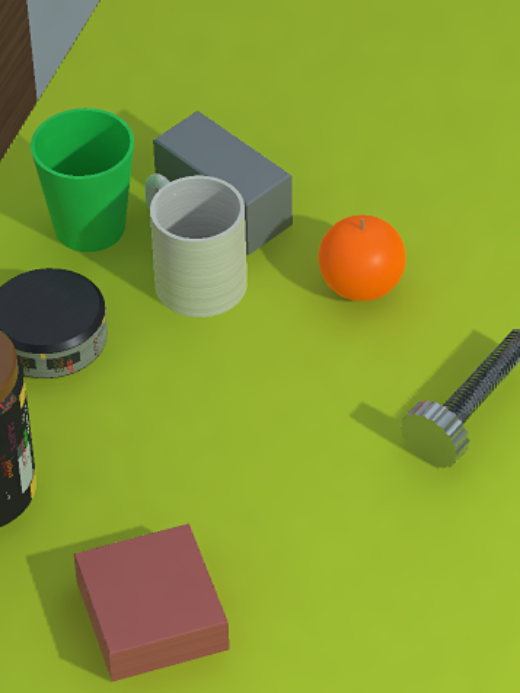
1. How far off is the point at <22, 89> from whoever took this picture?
I'd say 10.7 feet.
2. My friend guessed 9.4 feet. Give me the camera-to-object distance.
Roughly 10.7 feet.
